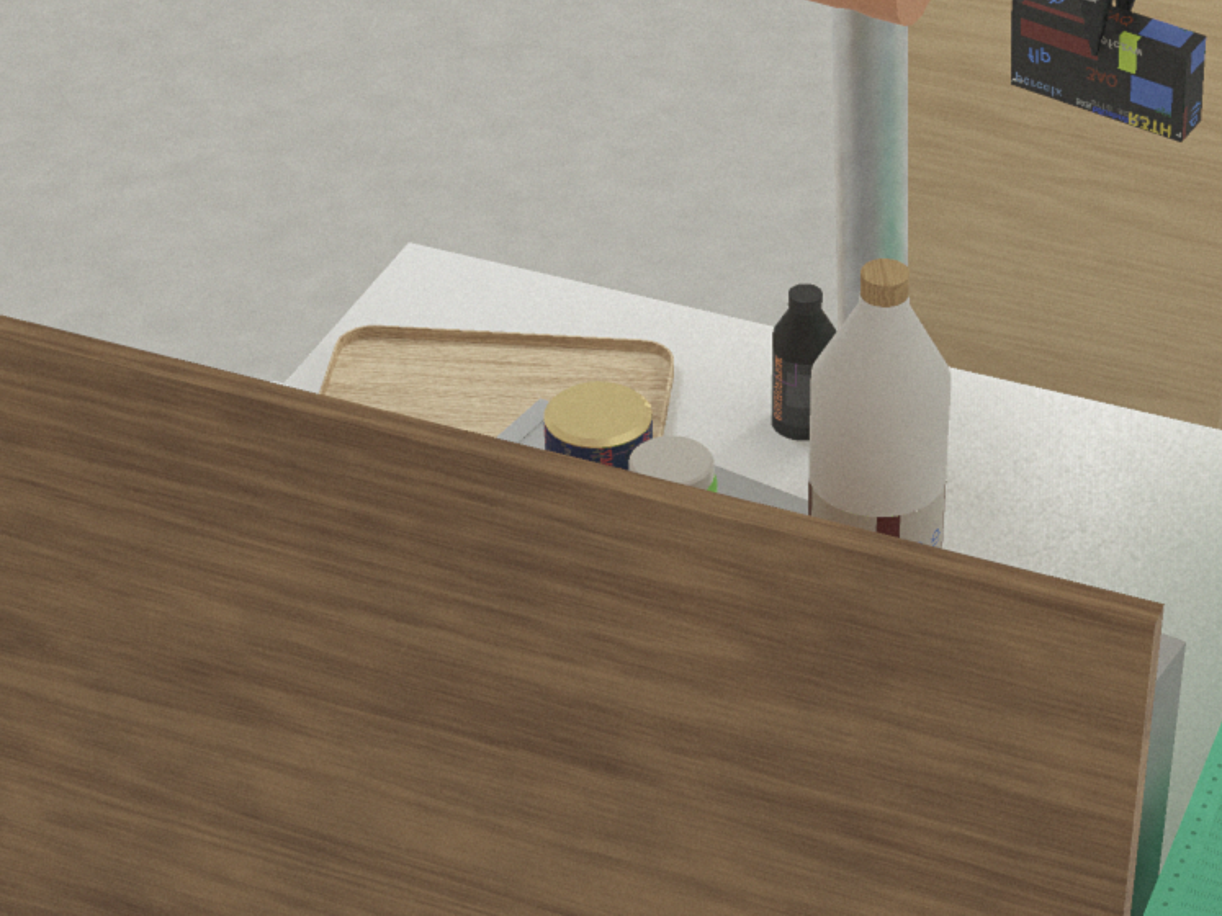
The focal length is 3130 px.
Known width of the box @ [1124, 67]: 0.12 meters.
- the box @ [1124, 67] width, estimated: 0.12 meters.
